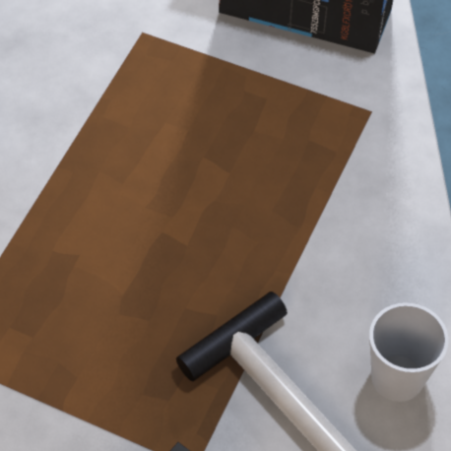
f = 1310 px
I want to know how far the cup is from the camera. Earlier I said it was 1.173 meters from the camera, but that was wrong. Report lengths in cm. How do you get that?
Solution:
Physical size: about 6.4 cm
Opposite edges: (370, 354), (446, 350)
Size in the image = sqrt((446 - 370)^2 + (354 - 350)^2) = 76 px
Depth = focal length * physical size / size in the image = 1310 * 6.4 / 76 = 110.3 cm
